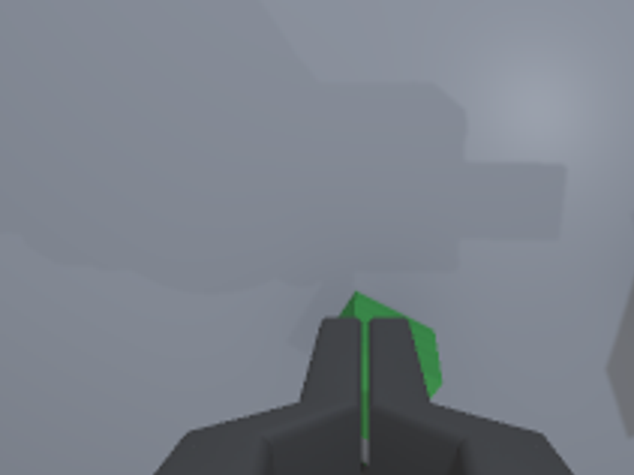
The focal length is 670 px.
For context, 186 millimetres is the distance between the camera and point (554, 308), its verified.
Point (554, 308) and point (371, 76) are 86 millimetres apart.
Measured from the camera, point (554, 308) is 186 millimetres away.
